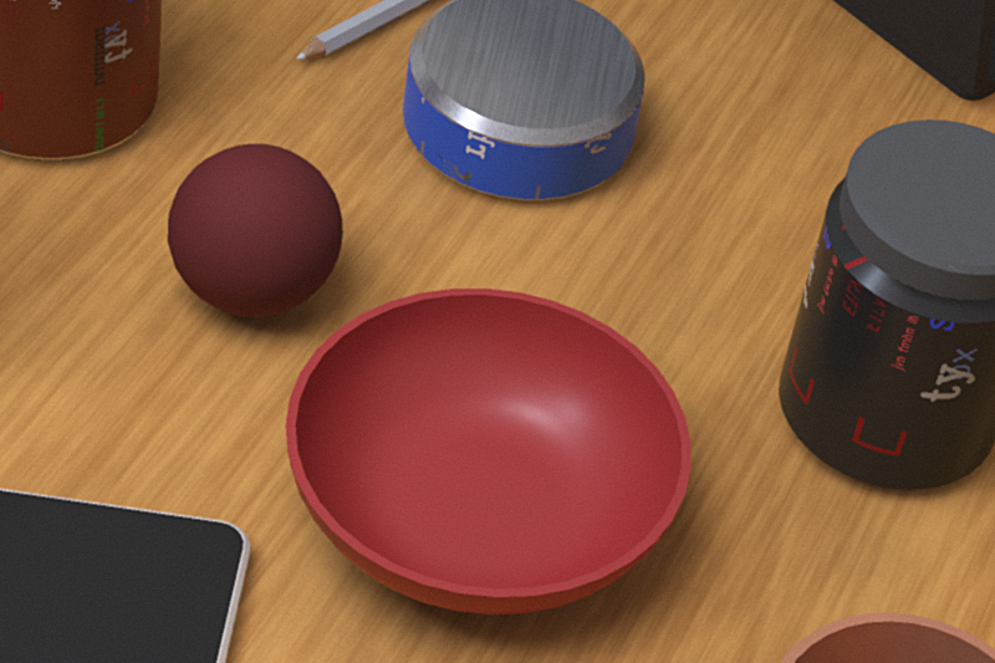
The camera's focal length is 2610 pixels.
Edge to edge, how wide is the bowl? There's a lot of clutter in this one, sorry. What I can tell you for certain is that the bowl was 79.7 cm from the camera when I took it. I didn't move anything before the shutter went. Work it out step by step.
Distance = 79.7 cm (from the question)
Edge pixels: (287, 451), (690, 451)
Span in the image = 690 - 287 = 403 px
Actual span = distance * span in the image / focal length = 79.7 * 403 / 2610 = 12.3 cm
